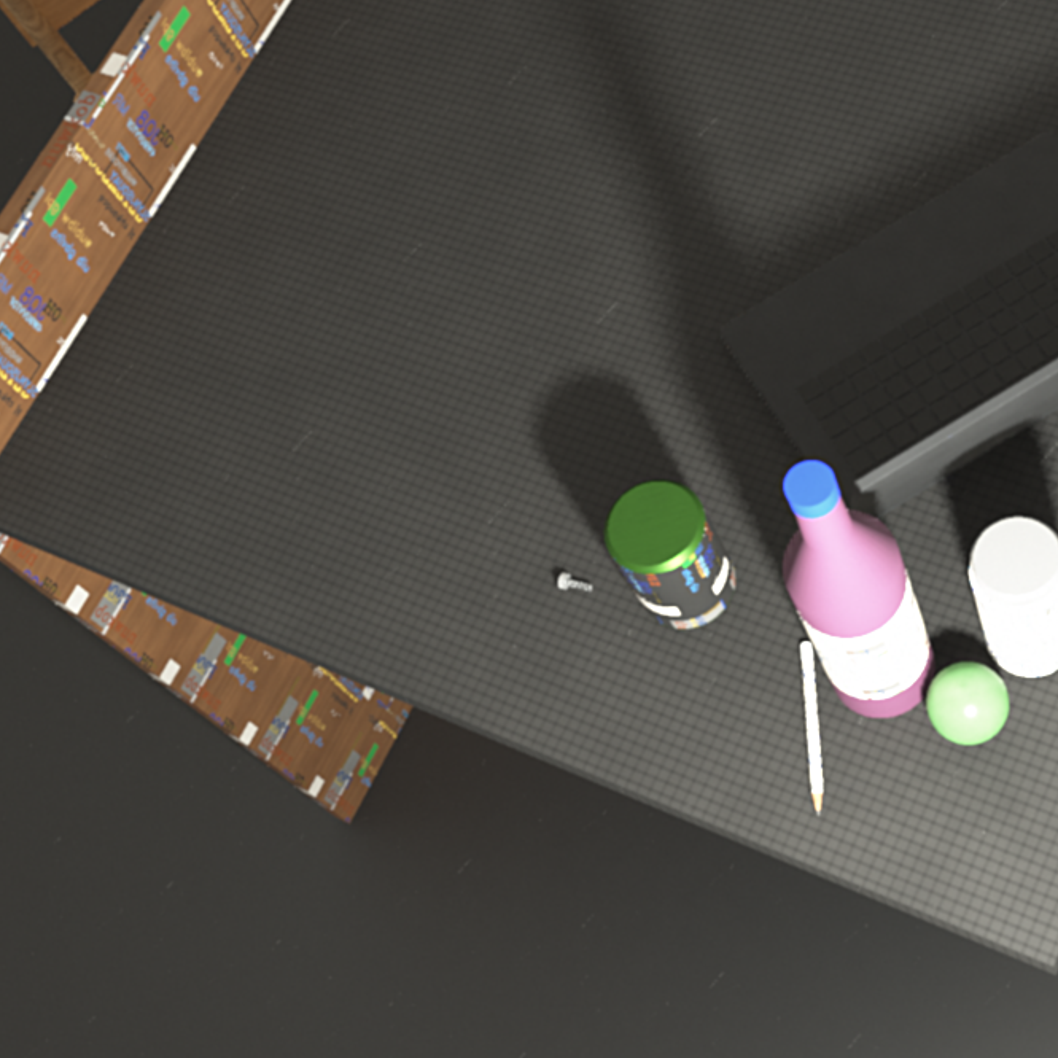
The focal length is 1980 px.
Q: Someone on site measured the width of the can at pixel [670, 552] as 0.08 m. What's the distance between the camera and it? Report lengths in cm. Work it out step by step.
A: True span ≈ 8.0 cm (your figure)
Edge pixels: (626, 577), (715, 531)
Span in the image = √((715 − 626)² + (577 − 531)²) = 100 px
Distance from the camera = focal length × true span / span in the image = 1980 × 8.0 / 100 = 158.4 cm
